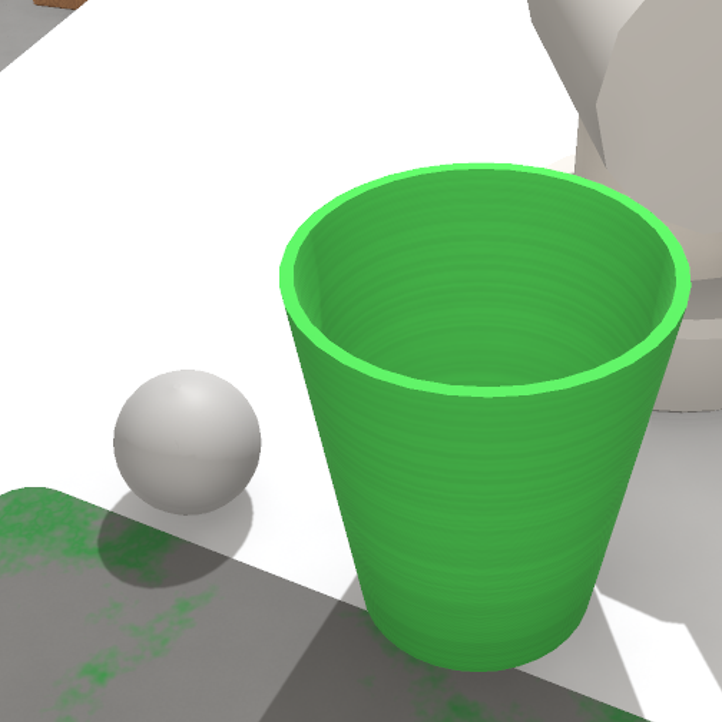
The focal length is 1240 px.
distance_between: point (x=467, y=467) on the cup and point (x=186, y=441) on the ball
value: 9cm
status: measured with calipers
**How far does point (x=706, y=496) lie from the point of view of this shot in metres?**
0.304 m

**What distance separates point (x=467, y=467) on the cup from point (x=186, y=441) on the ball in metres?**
0.09 m

